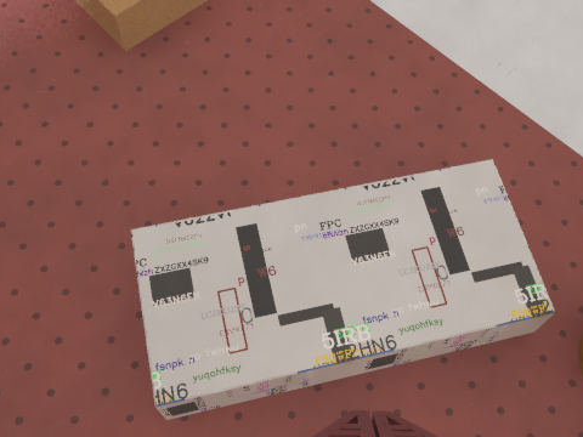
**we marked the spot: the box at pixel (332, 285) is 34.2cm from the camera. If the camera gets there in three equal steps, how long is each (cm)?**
11.4 cm.

